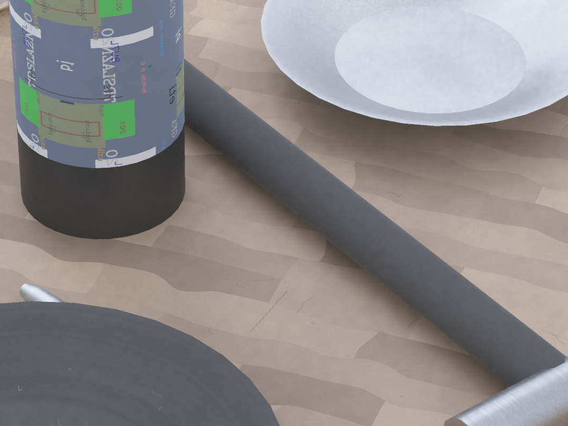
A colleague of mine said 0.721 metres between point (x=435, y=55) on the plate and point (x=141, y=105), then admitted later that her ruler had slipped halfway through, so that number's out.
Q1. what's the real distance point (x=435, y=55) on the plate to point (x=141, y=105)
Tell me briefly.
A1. Around 0.208 metres.

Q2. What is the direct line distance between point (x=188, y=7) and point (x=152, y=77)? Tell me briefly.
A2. roughly 0.202 metres

